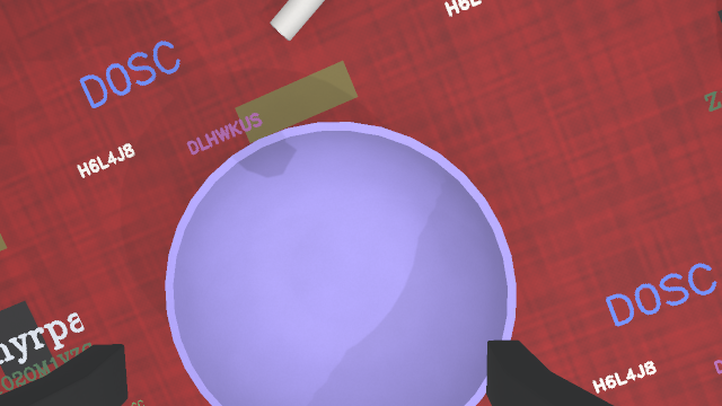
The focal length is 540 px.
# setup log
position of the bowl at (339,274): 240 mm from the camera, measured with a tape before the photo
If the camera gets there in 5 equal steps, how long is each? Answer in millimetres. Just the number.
48
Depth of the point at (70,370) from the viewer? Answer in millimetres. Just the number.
118
